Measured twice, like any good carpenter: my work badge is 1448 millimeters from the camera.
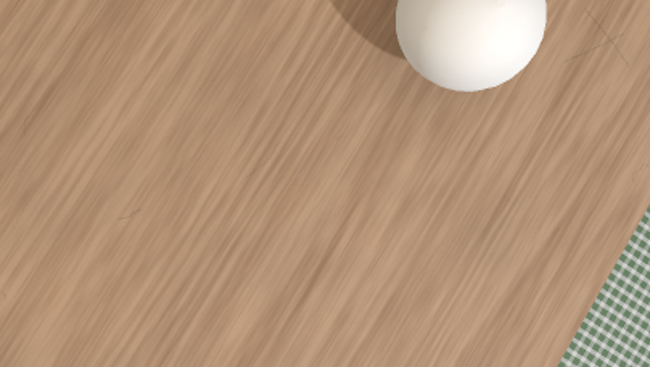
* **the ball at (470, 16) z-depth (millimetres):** 334
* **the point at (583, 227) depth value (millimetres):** 424
